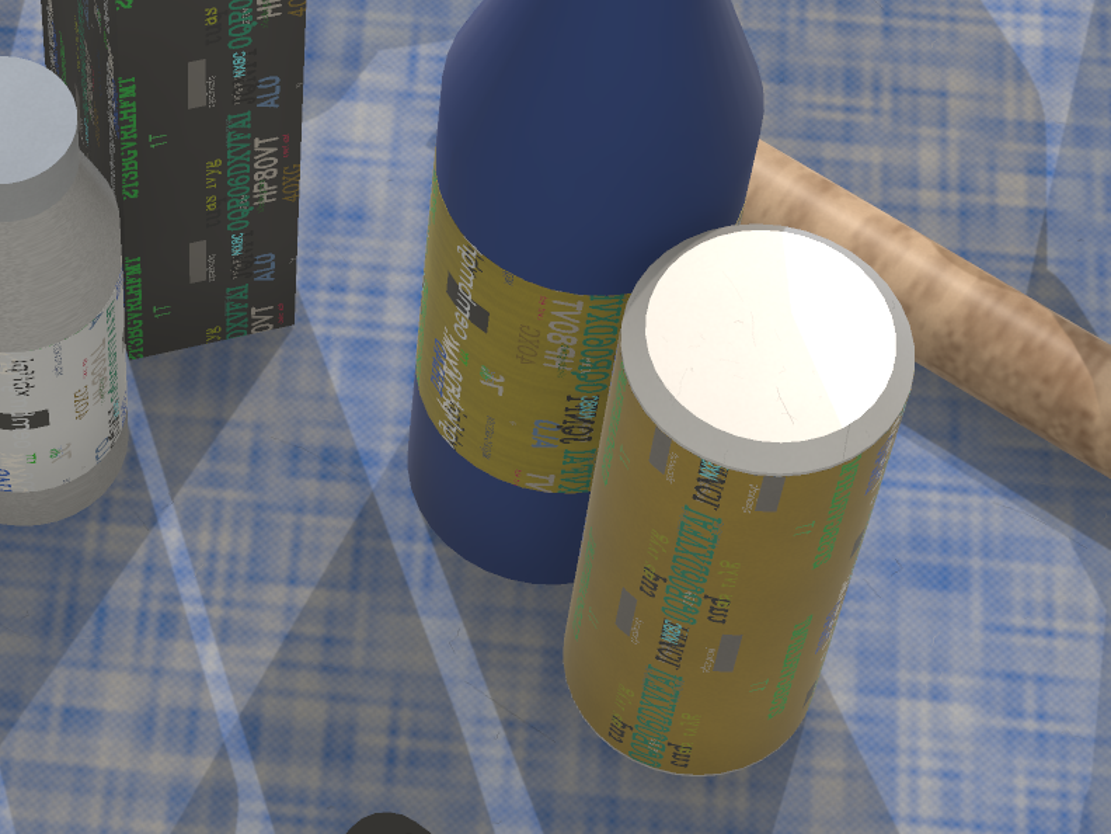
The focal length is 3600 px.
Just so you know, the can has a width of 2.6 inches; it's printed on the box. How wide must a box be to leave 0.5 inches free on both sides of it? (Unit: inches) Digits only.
3.6
